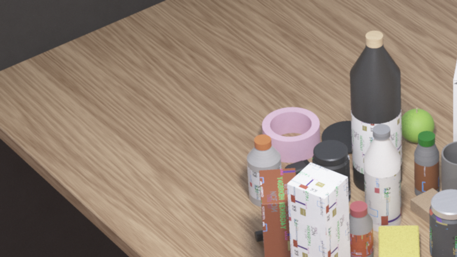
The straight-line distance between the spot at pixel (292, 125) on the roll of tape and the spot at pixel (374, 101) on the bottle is 1ft.
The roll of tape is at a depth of 14.5ft.
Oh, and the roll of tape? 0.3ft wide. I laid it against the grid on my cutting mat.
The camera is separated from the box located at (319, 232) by 12.6ft.
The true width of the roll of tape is 0.3ft.
